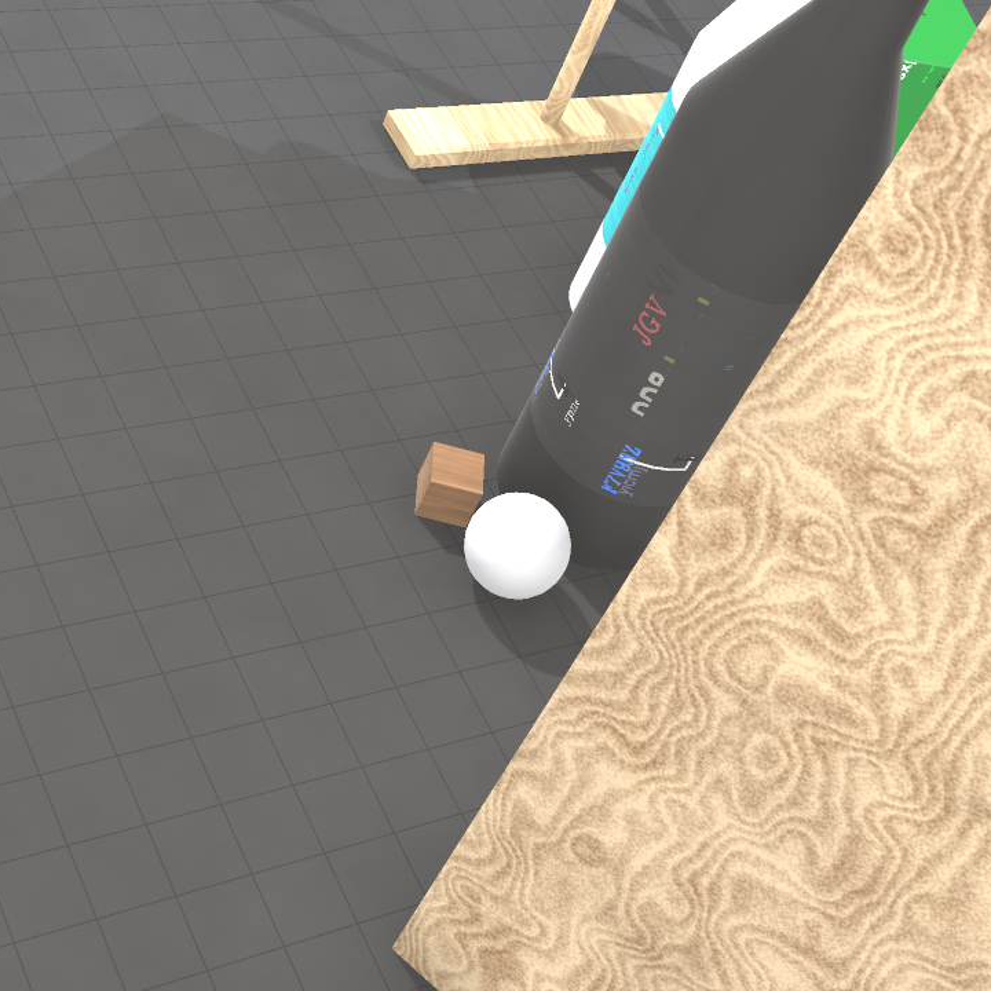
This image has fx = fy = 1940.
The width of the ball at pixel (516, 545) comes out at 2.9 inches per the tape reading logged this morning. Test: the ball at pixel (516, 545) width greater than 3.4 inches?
no
